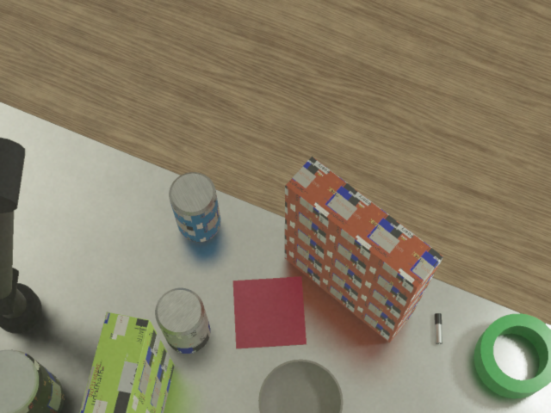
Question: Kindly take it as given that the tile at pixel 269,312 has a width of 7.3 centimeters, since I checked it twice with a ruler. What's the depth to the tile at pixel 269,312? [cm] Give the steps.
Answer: True size ≈ 7.3 cm, as given
Edges: (234, 314), (303, 310)
Size in the image = √((303 - 234)² + (314 - 310)²) = 69 px
Focal length ≈ 920 px
Depth = focal length · true size / size in the image = 920 · 7.3 / 69 = 97.3 cm
